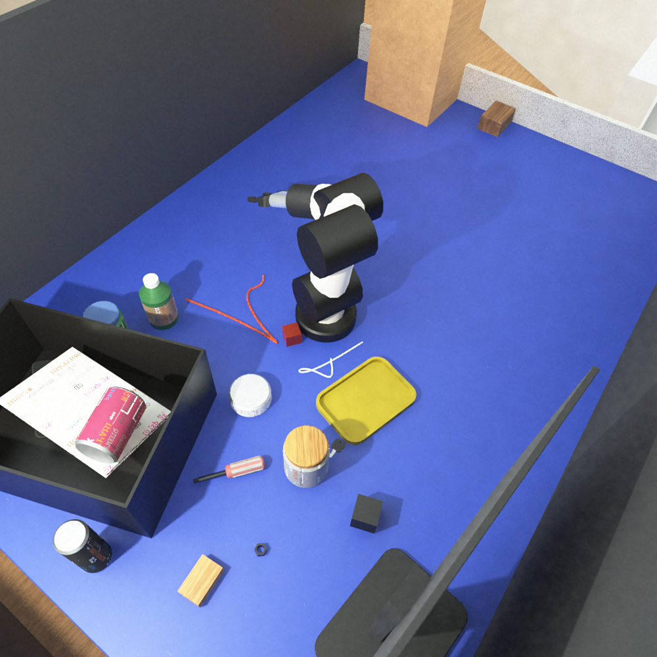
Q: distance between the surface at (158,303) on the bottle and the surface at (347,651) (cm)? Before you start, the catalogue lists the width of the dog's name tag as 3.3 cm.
~73.9 cm.
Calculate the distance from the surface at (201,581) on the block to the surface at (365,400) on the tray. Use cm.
~45.5 cm.
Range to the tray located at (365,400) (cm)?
~114.3 cm.
